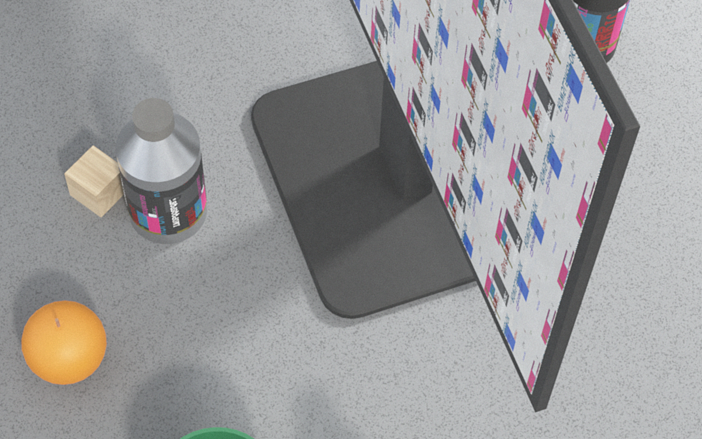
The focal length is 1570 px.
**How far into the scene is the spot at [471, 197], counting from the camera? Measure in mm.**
1023 mm.

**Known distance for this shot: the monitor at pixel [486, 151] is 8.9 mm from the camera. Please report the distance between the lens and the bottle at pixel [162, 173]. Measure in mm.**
1163 mm.

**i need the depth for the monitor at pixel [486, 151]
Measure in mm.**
8.9 mm can't be right. It looks like about 959 mm.

